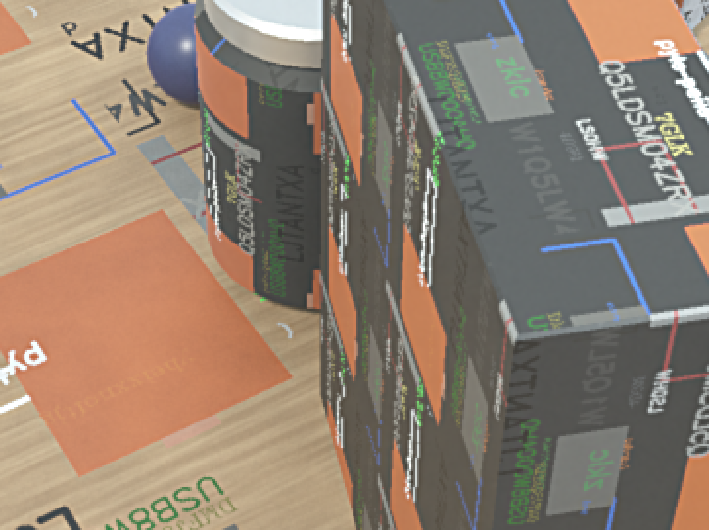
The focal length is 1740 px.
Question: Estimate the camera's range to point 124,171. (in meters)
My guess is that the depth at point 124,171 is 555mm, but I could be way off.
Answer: about 0.655 m

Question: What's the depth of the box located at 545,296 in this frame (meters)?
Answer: about 0.323 m

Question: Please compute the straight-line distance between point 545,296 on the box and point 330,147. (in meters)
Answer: about 0.173 m

